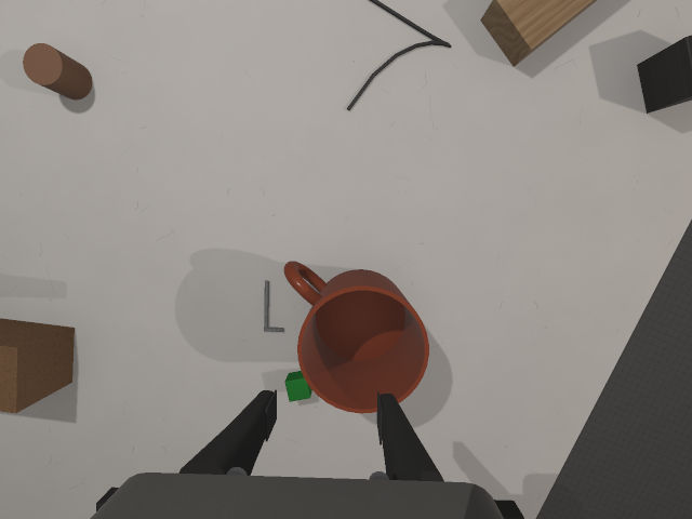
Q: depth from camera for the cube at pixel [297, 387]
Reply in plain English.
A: Maybe 297 mm.
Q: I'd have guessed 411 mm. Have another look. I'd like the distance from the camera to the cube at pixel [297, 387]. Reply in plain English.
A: Depth: 297 mm.
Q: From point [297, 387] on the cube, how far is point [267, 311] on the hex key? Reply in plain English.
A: Close to 75 mm.
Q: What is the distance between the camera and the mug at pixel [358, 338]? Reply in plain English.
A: It's about 308 mm away.
